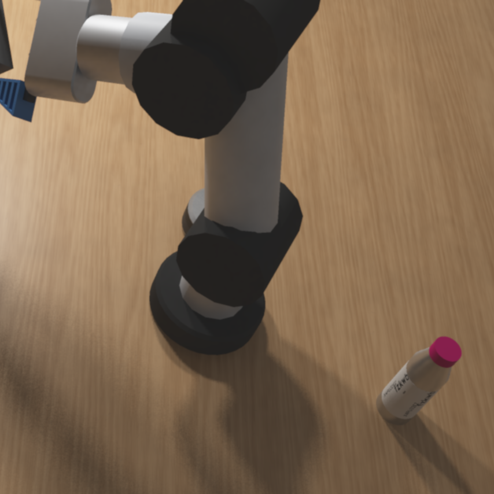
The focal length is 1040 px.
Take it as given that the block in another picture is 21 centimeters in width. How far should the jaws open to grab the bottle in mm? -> 42 mm.
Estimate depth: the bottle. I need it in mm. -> 1090 mm.
